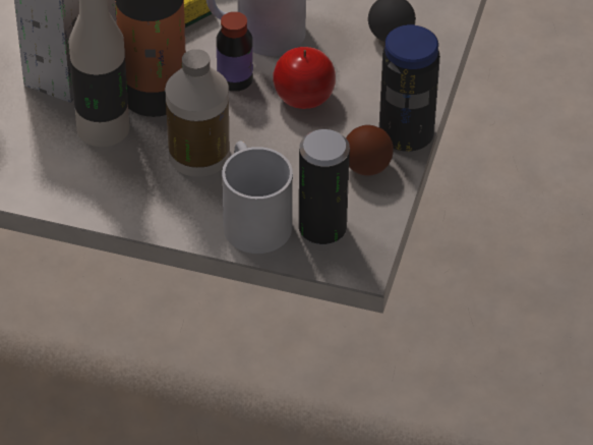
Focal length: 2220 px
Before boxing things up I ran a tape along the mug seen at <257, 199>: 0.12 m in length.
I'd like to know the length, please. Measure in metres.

No need to estimate: it's 0.12 m.

